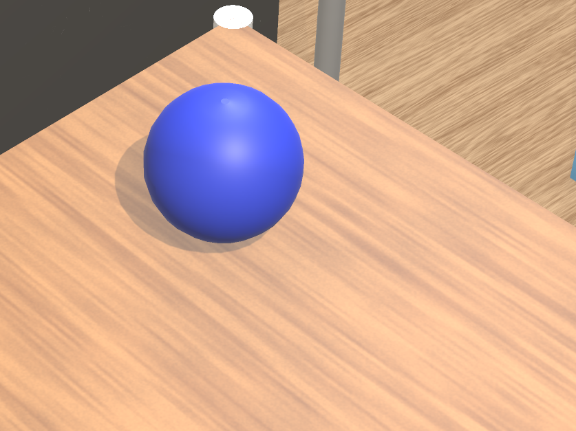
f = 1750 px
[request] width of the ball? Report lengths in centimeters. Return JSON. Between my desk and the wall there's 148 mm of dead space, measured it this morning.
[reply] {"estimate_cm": 3.9}
